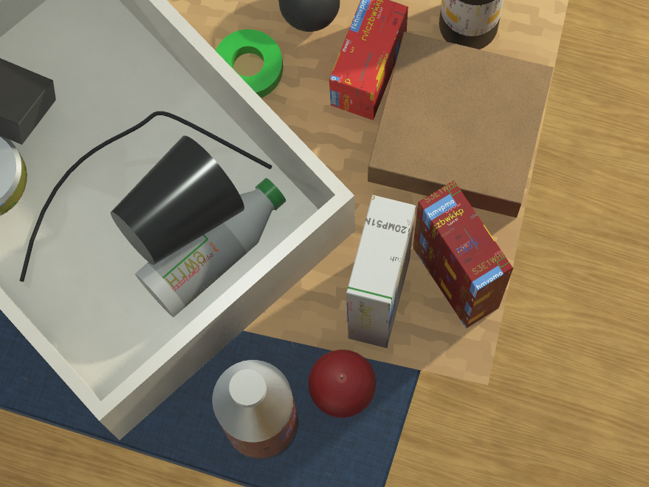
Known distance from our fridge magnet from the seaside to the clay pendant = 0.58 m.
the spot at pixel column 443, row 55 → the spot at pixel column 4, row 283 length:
0.48 m
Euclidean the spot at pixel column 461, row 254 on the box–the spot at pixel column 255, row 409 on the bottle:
0.22 m
